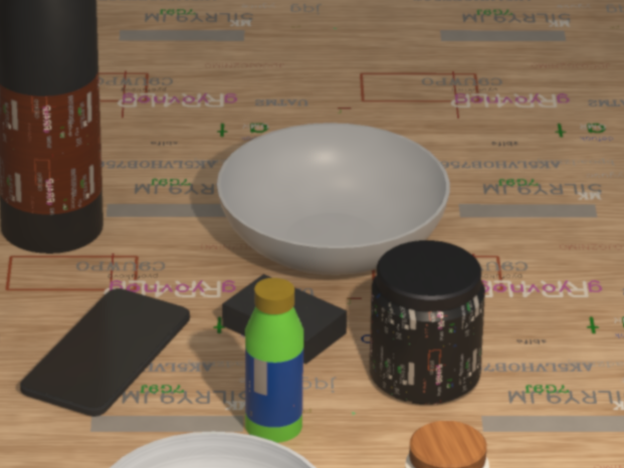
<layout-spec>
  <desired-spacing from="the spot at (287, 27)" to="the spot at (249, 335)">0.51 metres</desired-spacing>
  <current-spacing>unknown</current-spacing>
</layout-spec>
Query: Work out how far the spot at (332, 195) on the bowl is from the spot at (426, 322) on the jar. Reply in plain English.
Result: roughly 0.31 metres
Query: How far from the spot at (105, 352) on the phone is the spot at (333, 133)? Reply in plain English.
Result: It comes to 0.33 metres.
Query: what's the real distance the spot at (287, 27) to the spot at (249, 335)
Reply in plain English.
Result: roughly 0.64 metres
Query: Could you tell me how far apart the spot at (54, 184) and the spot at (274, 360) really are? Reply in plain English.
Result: It's about 0.32 metres.
